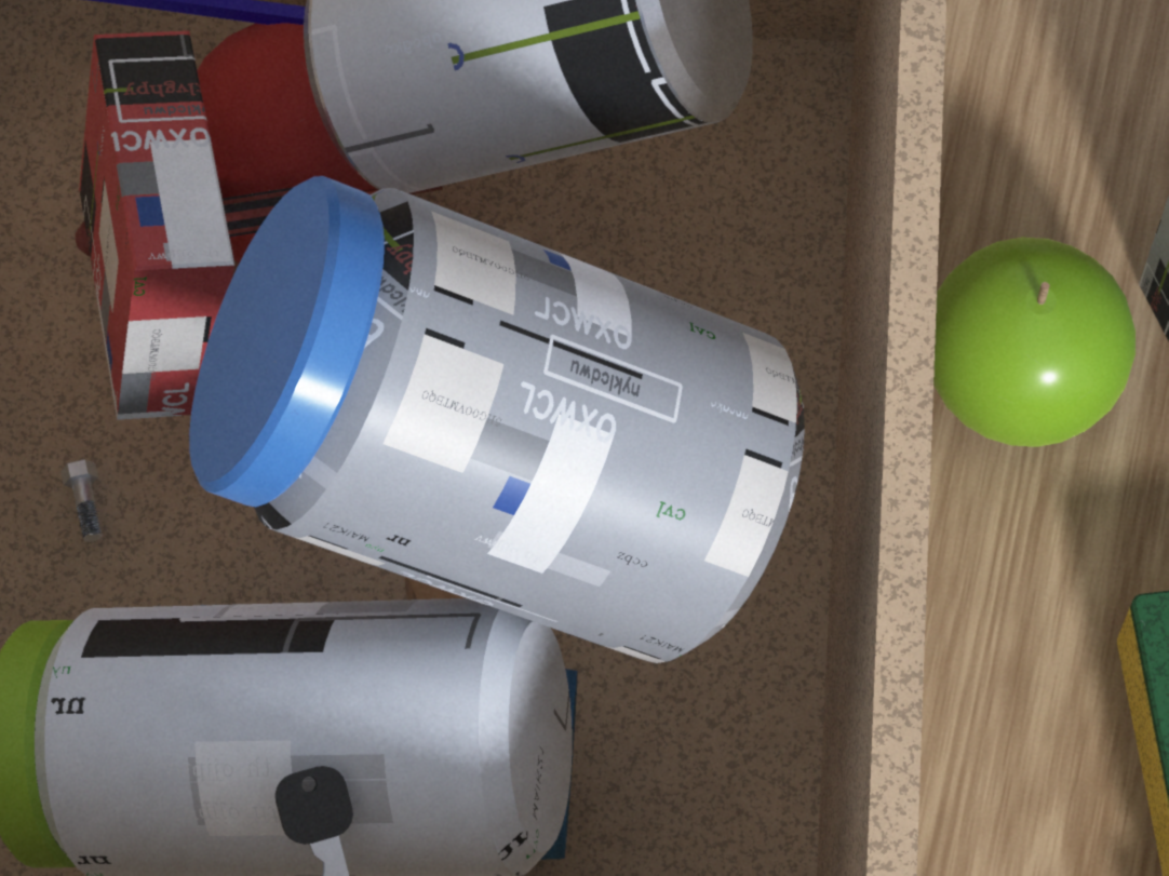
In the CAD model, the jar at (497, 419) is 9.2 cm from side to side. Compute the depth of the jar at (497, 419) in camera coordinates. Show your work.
True size: about 9.2 cm (your figure)
Edges: (435, 586), (565, 255)
Size in the image = sqrt((565 - 435)^2 + (586 - 255)^2) = 356 px
Focal length: about 3760 px
Distance from the camera = focal length * true size / size in the image = 3760 * 9.2 / 356 = 97.2 cm
